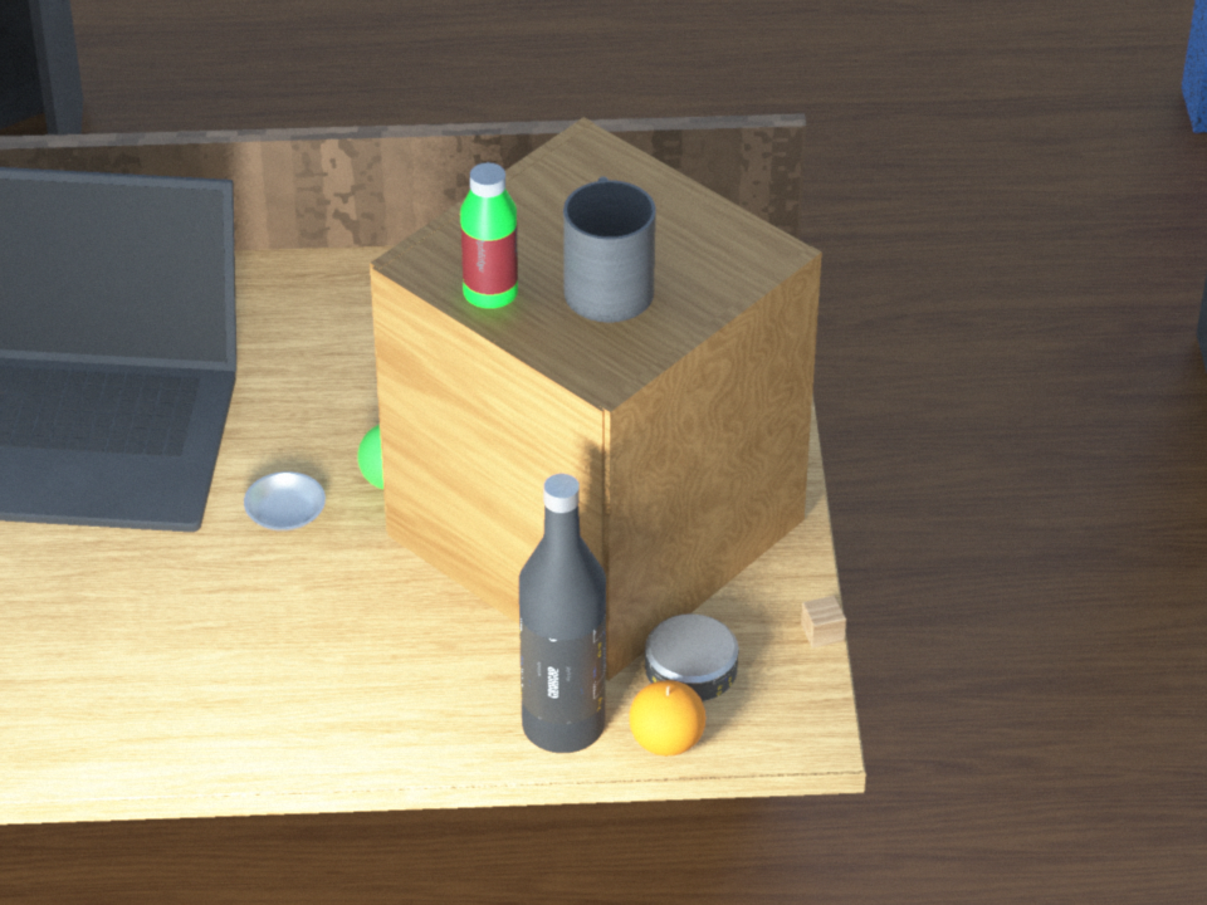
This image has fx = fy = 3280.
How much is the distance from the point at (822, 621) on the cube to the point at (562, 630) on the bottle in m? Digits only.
0.3
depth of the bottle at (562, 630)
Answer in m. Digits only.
2.83
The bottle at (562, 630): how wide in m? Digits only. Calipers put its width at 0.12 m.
0.12
